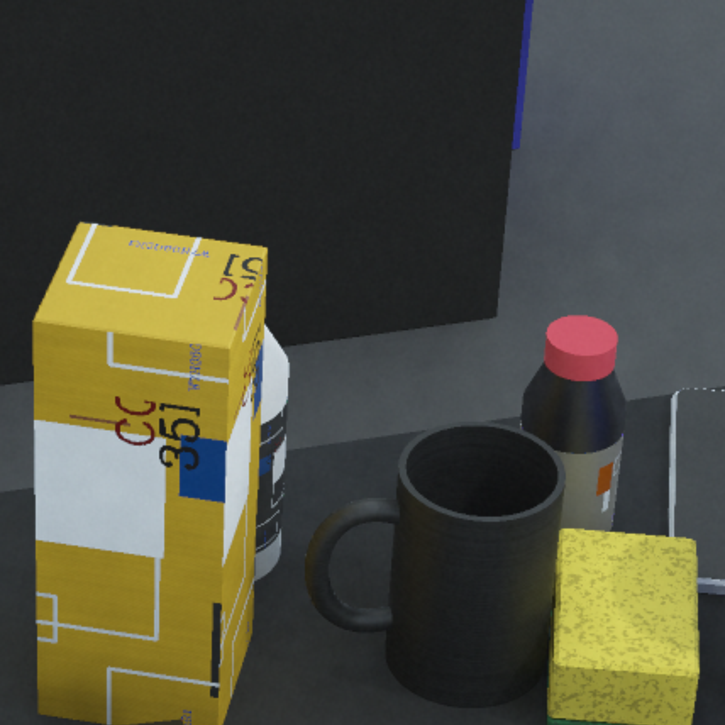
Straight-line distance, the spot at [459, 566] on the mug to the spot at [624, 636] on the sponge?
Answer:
The distance is about 0.08 m.
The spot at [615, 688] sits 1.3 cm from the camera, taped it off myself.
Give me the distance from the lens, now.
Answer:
1.3 cm can't be right. It looks like about 1.29 m.
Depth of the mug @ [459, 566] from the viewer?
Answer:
About 1.27 m.
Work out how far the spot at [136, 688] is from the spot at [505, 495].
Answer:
Around 0.17 m.
